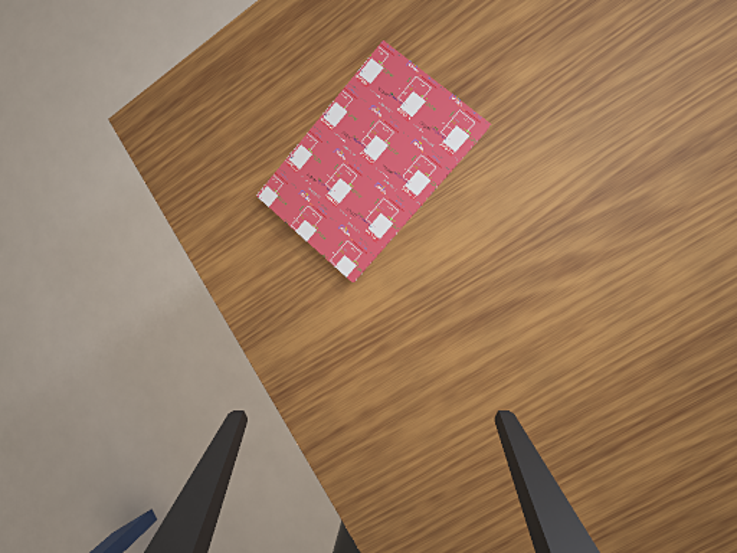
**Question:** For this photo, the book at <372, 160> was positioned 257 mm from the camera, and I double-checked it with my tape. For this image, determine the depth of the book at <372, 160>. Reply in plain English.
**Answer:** The range from the camera to the book at <372, 160> is 257 mm.

